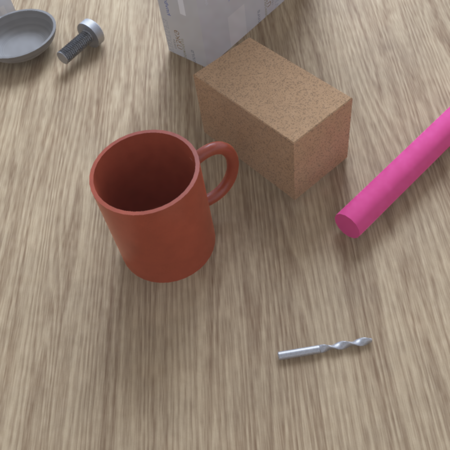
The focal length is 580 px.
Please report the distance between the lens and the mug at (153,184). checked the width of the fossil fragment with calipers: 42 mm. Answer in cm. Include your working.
Actual size ≈ 9.4 cm
Opposite edges: (92, 193), (211, 216)
Size in the image = √((211 − 92)² + (216 − 193)²) = 121 px
Depth = focal length × actual size / size in the image = 580 × 9.4 / 121 = 45.1 cm
